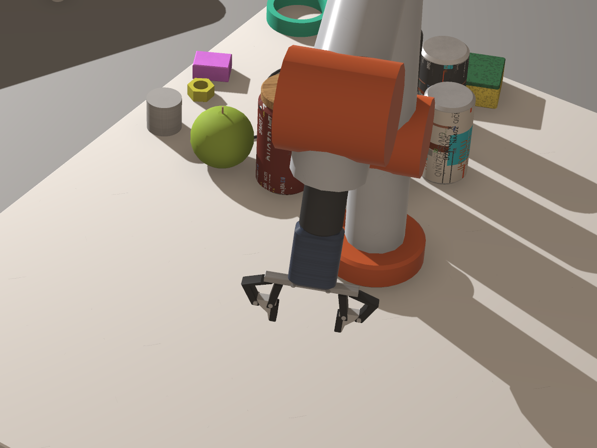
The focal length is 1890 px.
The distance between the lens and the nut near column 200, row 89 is 2.57 m.
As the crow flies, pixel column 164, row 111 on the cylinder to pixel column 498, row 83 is 0.46 m.
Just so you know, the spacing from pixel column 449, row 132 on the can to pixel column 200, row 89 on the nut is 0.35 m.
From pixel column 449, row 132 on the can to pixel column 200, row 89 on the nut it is 0.35 m.
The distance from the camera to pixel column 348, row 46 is 1.62 m.
